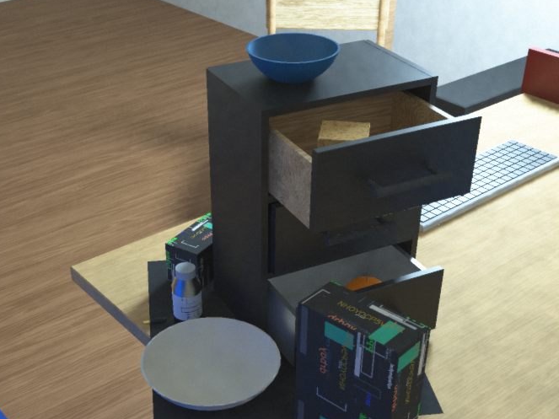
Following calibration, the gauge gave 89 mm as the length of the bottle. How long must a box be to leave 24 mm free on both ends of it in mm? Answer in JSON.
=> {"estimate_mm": 137}
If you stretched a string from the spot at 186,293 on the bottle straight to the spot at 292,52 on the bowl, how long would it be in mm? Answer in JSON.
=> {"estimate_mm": 379}
